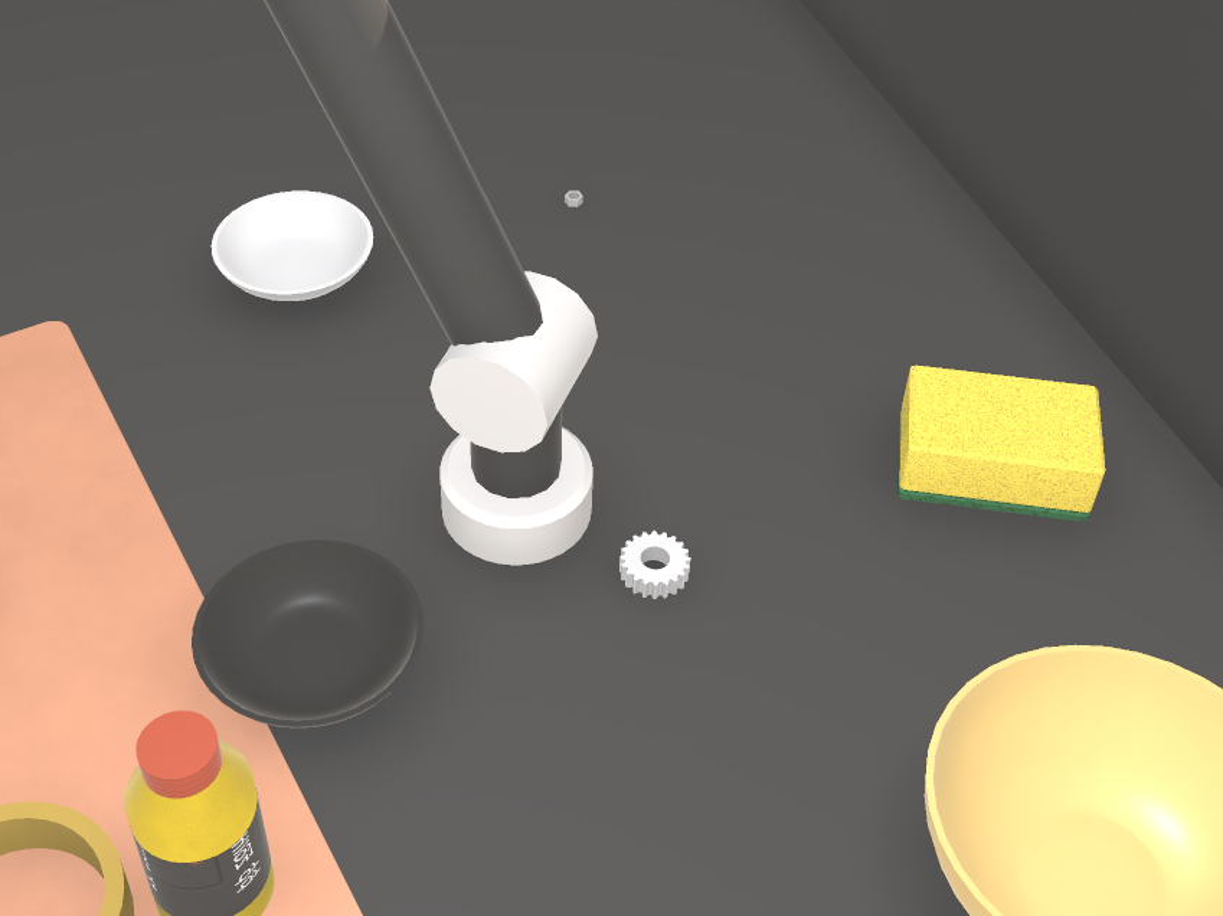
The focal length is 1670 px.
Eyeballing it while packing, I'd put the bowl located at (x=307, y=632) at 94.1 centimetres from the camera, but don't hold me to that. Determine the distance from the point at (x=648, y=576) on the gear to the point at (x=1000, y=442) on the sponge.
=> 18.6 centimetres
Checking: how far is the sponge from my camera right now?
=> 81.8 centimetres
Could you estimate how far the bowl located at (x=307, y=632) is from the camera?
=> 77.9 centimetres
